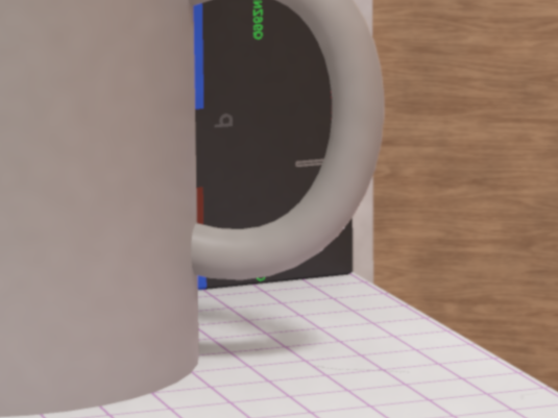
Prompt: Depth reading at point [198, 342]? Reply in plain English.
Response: The camera is separated from point [198, 342] by 57 centimeters.

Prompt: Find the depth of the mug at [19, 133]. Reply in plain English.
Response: The mug at [19, 133] is at a depth of 51 centimeters.

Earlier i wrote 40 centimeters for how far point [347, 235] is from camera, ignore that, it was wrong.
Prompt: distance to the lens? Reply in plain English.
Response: The distance between the lens and point [347, 235] is 63 centimeters.

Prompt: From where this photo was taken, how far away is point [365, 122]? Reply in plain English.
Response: In camera coordinates, point [365, 122] has a depth of 54 centimeters.

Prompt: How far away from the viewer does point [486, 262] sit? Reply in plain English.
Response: The scene depth at point [486, 262] is 345 centimeters.

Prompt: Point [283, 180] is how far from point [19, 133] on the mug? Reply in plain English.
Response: From point [19, 133] on the mug to point [283, 180] it is 12 centimeters.

